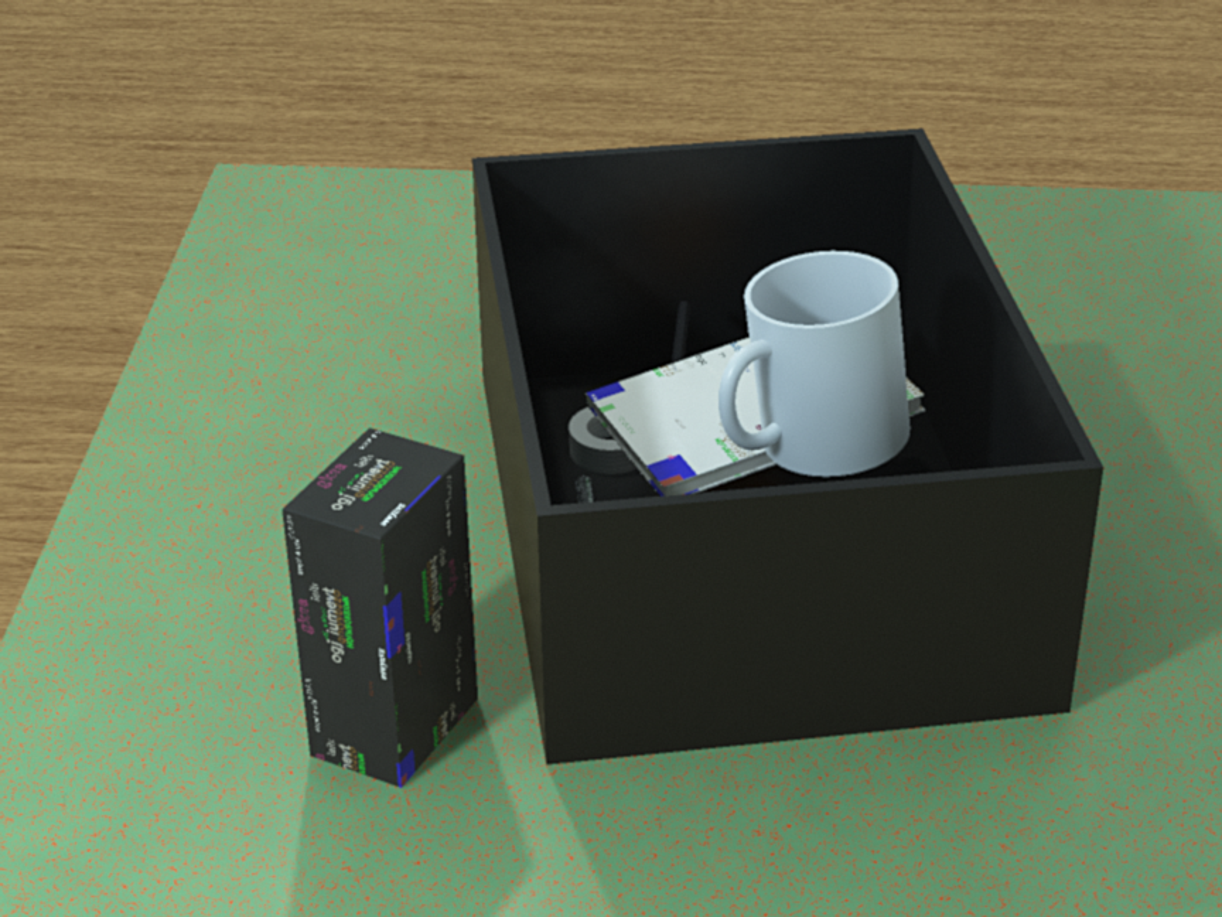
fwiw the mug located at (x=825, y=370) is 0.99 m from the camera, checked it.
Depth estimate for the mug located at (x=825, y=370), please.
0.99 m
